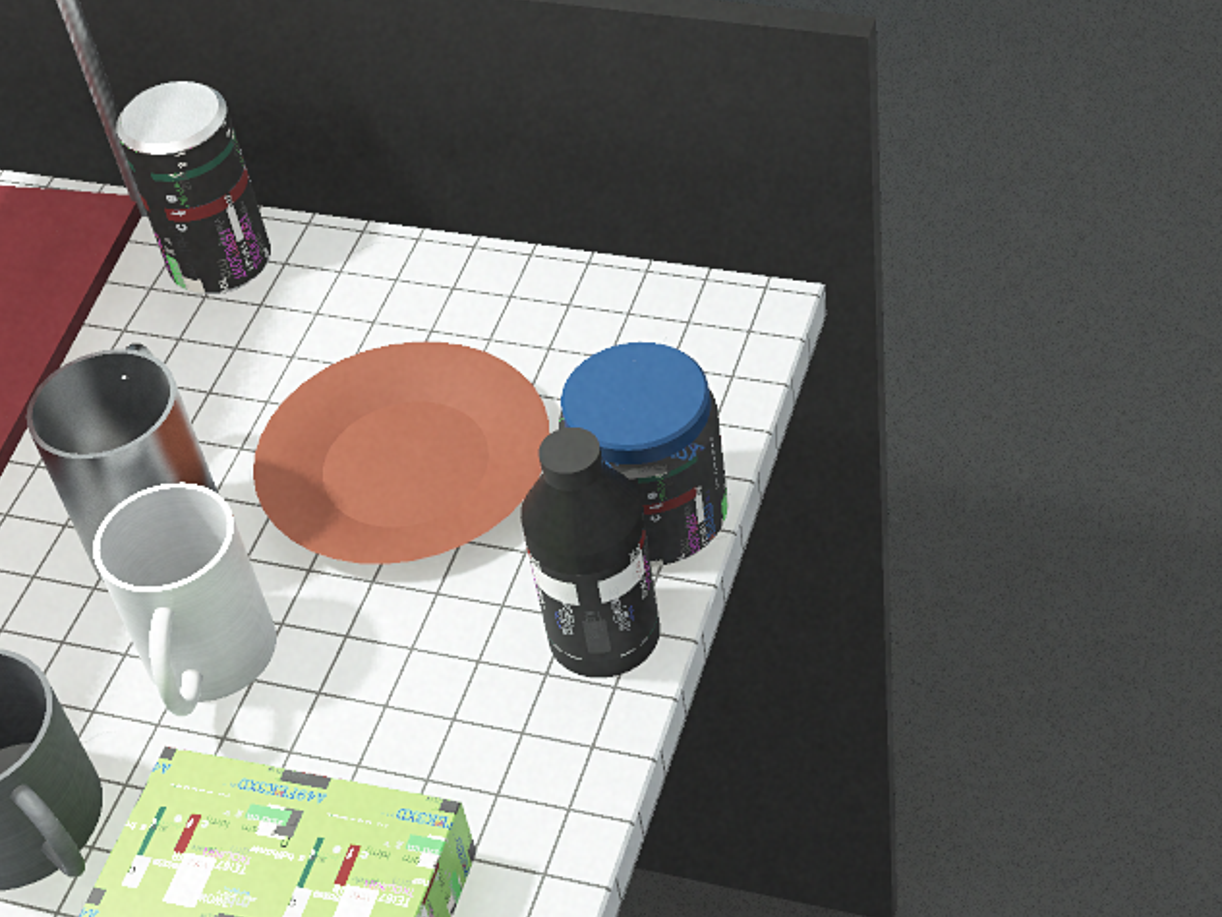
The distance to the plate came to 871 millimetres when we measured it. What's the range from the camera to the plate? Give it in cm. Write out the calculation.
Depth ≈ 87.1 cm (from the question)
There's nothing to calculate: the depth is 87.1 cm.
